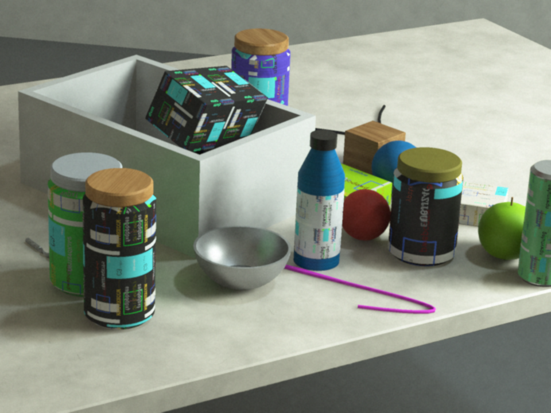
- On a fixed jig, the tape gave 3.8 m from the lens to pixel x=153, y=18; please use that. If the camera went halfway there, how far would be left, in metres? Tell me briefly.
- That comes to 1.9 m.
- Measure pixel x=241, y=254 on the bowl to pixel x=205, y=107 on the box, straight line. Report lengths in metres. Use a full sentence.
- Measured in 3D, the distance from pixel x=241, y=254 on the bowl to pixel x=205, y=107 on the box is 0.15 m.
